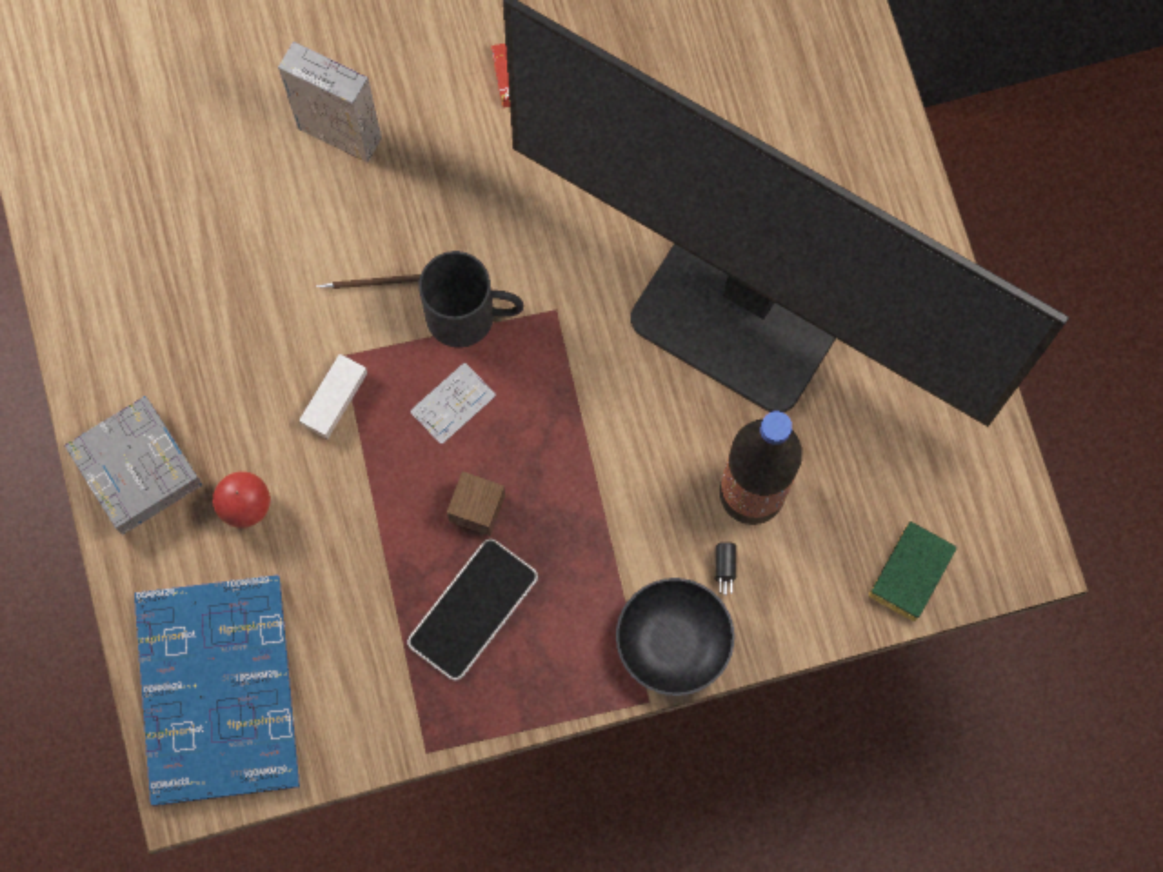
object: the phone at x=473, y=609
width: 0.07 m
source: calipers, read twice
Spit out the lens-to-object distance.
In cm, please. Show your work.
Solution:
Actual size = 7.0 cm (from the question)
Edge pixels: (448, 590), (498, 629)
Size in pixels = √((498 - 448)² + (629 - 590)²) = 63 px
Focal length ≈ 2160 px
Depth = focal length · actual size / size in pixels = 2160 · 7.0 / 63 = 240.0 cm
